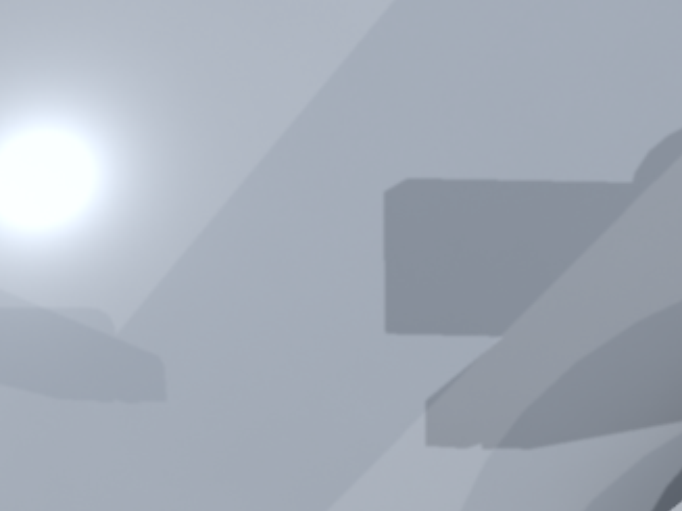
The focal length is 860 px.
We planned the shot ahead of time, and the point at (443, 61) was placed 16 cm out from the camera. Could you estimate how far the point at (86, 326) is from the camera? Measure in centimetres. Approximately 19.1 cm
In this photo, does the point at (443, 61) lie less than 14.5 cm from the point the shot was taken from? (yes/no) No
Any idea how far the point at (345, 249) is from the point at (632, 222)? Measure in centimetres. Approximately 5.9 cm
